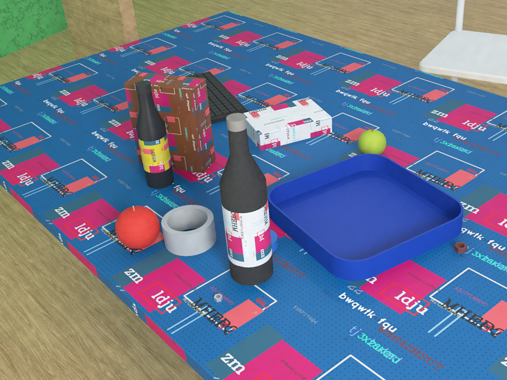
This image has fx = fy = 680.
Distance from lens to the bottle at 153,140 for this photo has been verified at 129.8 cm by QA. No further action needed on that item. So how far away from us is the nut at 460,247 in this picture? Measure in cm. About 112 cm.
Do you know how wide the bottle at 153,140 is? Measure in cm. About 5.5 cm.
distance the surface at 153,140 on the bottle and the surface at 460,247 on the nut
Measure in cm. About 59.5 cm.
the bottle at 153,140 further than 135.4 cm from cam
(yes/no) No.
